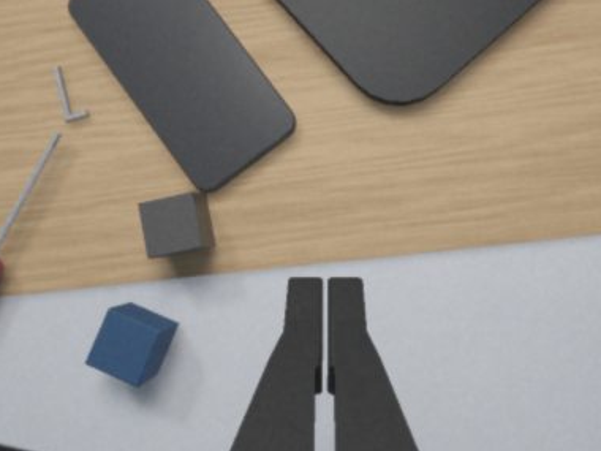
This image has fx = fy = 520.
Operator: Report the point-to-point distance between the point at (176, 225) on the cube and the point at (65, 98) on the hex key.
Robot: Approx. 112 mm
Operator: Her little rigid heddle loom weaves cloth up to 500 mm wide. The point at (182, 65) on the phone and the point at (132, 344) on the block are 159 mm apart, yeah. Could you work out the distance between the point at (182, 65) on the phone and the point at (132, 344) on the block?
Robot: 159 mm
